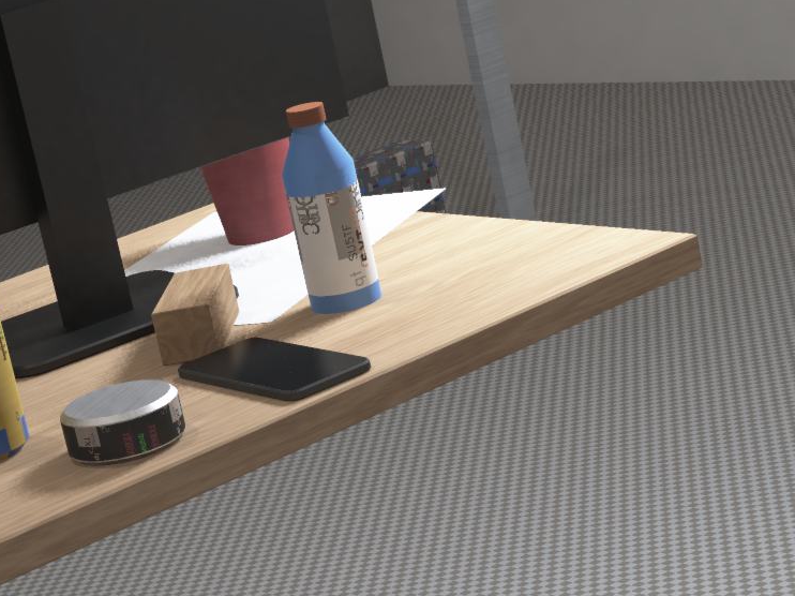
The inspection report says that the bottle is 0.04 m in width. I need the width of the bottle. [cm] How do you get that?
Real size = 4.0 cm (given)
So the width is 4.0 cm.
